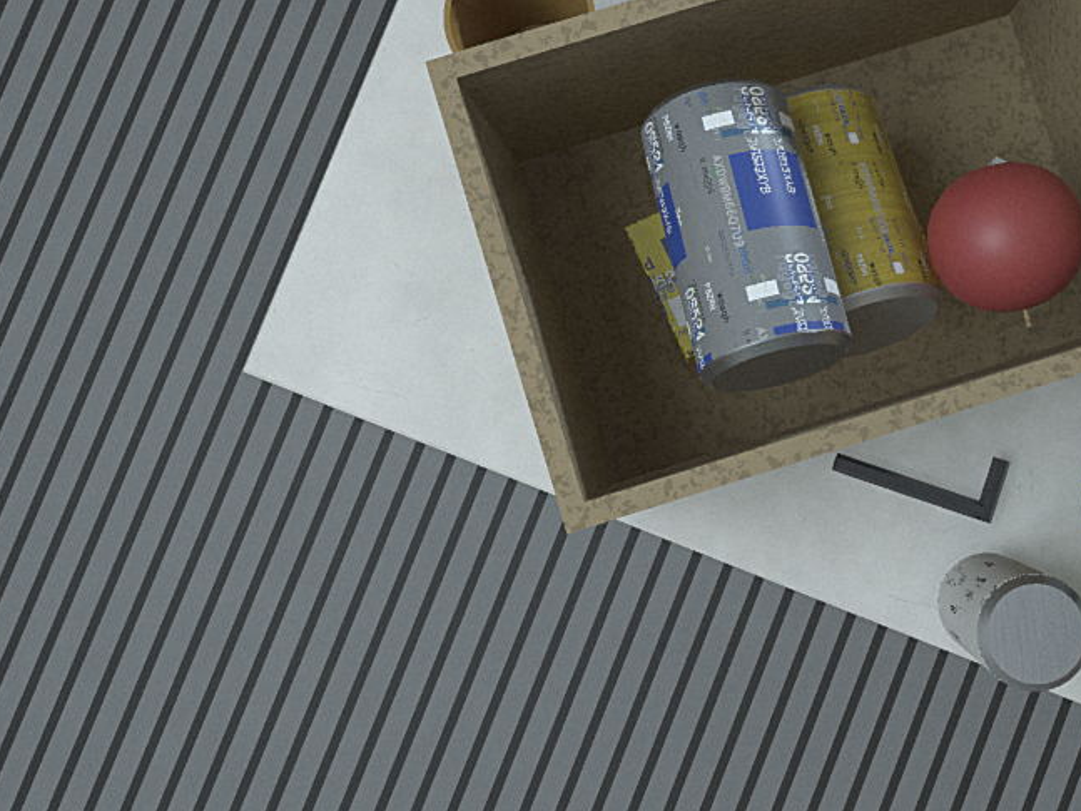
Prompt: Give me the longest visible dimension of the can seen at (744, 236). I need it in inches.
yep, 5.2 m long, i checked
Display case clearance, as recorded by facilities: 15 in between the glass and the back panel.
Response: That 5.2 m doesn't fit this picture. I'd estimate 5.2 in.

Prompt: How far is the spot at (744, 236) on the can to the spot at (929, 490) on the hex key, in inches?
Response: 10.1 in

